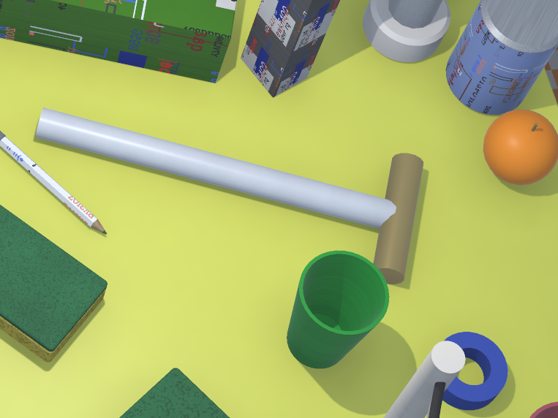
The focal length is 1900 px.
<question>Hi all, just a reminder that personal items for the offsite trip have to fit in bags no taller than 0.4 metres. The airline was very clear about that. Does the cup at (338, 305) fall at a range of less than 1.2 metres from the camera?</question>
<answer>no</answer>
